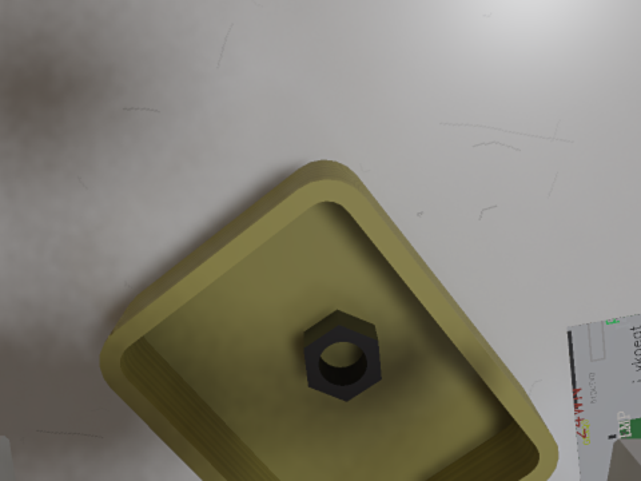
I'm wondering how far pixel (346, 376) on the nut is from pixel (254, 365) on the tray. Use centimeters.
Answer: 2.6 cm
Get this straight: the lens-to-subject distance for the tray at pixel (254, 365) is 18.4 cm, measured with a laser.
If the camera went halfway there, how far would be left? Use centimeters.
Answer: 9.2 cm
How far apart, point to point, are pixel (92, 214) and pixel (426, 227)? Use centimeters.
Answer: 8.7 cm
